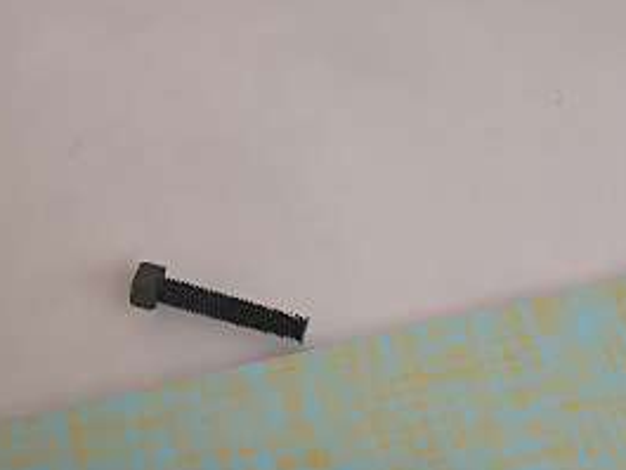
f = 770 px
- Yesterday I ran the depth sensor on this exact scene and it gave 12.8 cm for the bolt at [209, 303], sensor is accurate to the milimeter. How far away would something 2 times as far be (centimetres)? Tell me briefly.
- That would be 25.6 cm.
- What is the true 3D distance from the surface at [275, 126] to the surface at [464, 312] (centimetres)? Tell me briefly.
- Going straight from the surface at [275, 126] to the surface at [464, 312] covers 5.3 cm.
